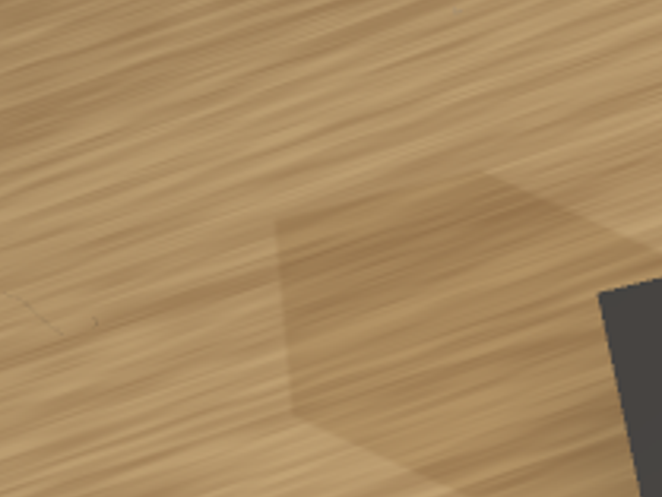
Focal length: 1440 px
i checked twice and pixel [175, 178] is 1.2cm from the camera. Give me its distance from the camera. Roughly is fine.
About 35cm, going by the photo. Is 1.2cm a typo?
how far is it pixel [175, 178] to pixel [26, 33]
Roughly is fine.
7cm
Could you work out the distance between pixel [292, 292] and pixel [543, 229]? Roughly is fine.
6cm
